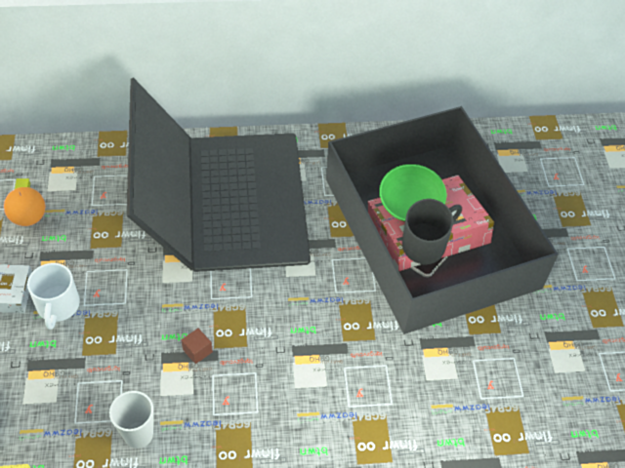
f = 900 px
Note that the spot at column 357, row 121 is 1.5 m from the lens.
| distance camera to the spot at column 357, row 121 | 1.5 m |
